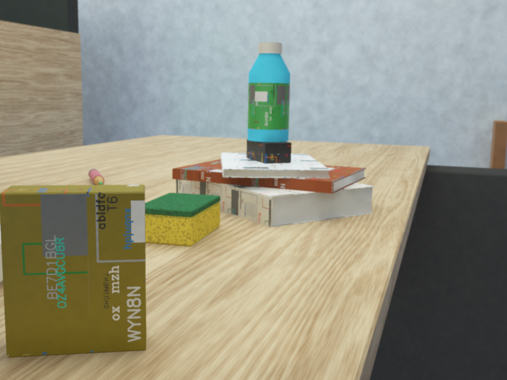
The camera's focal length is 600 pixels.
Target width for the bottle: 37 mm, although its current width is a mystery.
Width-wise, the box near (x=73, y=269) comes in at 73 mm.
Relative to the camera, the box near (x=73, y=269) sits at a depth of 319 mm.
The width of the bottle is 51 mm.
